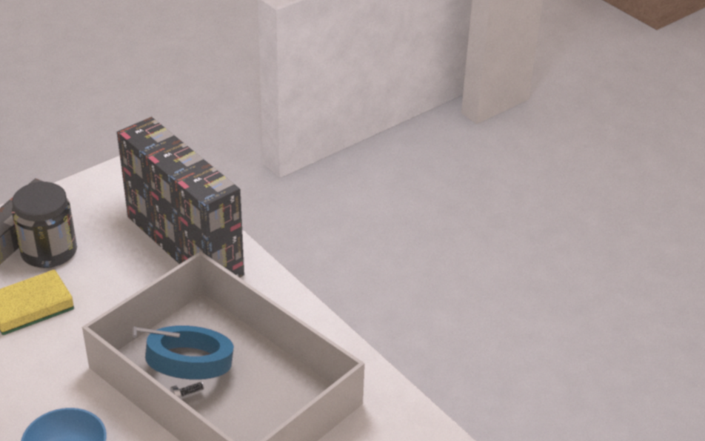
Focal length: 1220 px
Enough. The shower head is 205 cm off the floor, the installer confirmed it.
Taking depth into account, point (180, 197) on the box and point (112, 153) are 134 cm apart.
